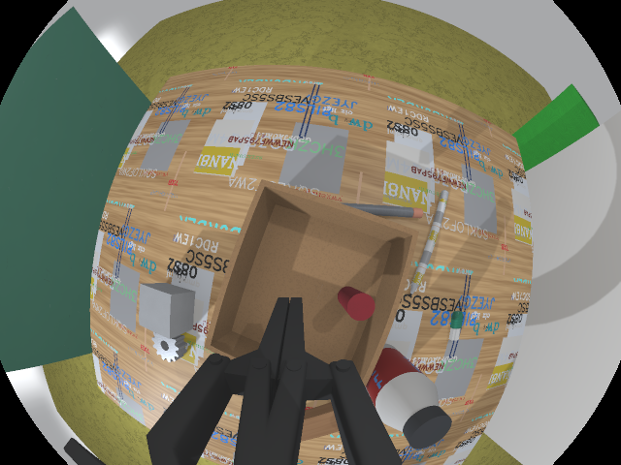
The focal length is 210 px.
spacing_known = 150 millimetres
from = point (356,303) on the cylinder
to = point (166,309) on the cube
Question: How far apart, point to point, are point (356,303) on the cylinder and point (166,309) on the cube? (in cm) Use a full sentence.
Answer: Measured in 3D, the distance from point (356,303) on the cylinder to point (166,309) on the cube is 15 centimetres.

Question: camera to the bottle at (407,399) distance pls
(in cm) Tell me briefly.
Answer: The bottle at (407,399) sits 8.3 centimetres from the camera.

